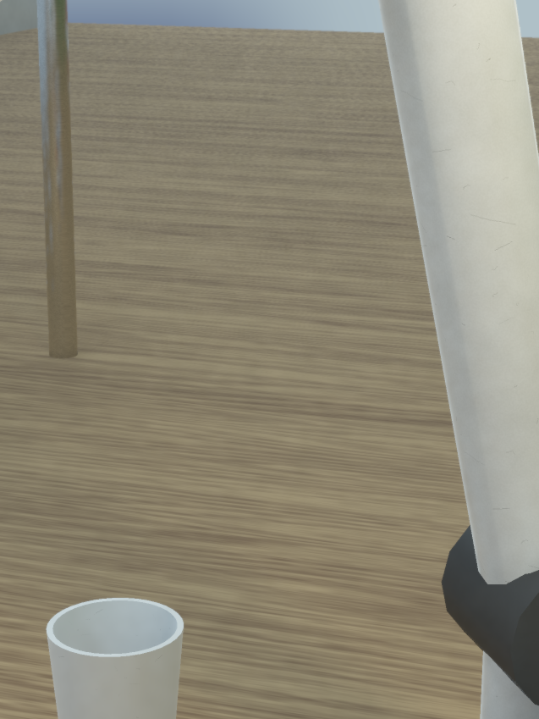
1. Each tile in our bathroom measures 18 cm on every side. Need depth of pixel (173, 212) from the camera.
That's 235.4 cm.
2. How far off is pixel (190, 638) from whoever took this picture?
Looks like 104.3 cm.
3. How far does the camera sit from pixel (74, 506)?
Pixel (74, 506) sits about 125.8 cm away.
